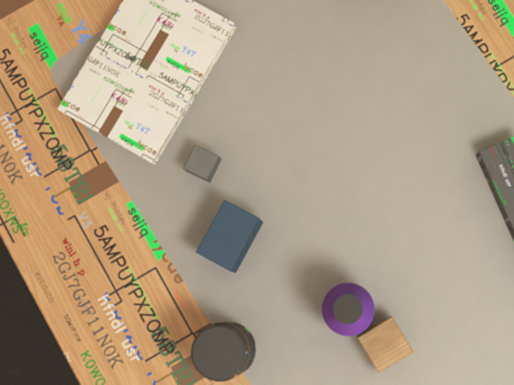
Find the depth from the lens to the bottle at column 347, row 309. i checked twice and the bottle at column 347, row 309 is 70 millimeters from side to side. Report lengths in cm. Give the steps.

Real size ≈ 7.0 cm, as given
Edge pixels: (322, 309), (373, 309)
Size in the image = 373 − 322 = 51 px
Focal length ≈ 1080 px
Distance from the camera = focal length × real size / size in the image = 1080 × 7.0 / 51 = 148.2 cm
